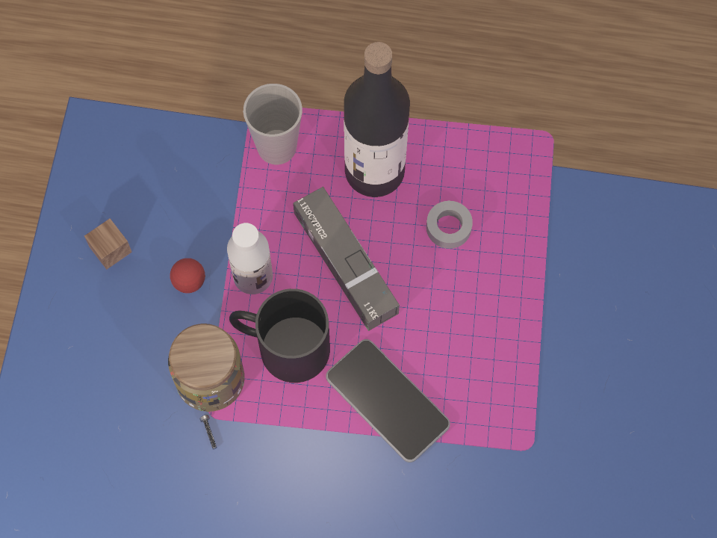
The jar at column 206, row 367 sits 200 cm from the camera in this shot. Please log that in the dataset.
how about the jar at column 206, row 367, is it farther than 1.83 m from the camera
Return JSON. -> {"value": true}
